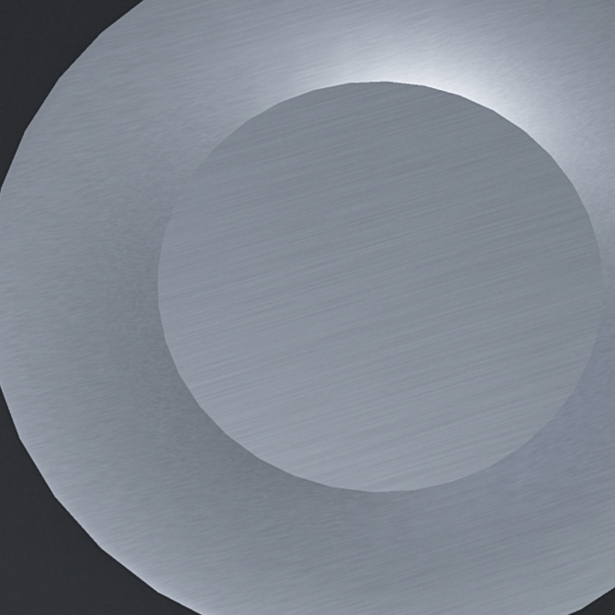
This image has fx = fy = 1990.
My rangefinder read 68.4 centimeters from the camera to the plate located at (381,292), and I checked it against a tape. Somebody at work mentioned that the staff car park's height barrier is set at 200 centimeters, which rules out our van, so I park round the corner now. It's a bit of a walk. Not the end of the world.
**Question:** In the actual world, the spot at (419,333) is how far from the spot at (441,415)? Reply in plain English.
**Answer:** The Euclidean distance from the spot at (419,333) to the spot at (441,415) measures 3 centimeters.

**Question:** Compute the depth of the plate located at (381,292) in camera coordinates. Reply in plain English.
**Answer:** The plate located at (381,292) has a depth from the camera of 68.4 centimeters.

